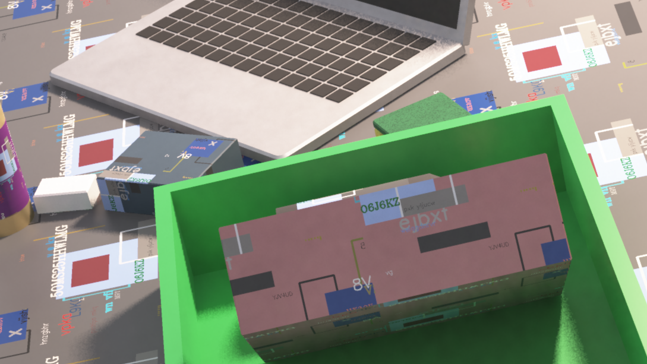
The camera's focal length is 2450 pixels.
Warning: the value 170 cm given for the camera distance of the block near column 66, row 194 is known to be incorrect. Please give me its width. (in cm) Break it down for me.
Depth ≈ 189.3 cm
Edge pixels: (64, 177), (67, 211)
Apparent size = √((67 − 64)² + (211 − 177)²) = 34 px
Actual size = depth × apparent size / focal length = 189.3 × 34 / 2450 = 2.6 cm
